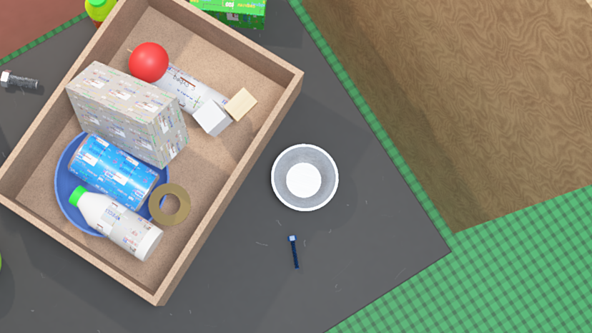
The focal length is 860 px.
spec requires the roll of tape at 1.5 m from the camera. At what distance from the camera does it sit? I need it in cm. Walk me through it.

Actual span ≈ 6.1 cm
Opposite edges: (149, 204), (190, 204)
Span in pixels = 190 - 149 = 41 px
Depth = focal length · actual span / span in pixels = 860 · 6.1 / 41 = 128.0 cm
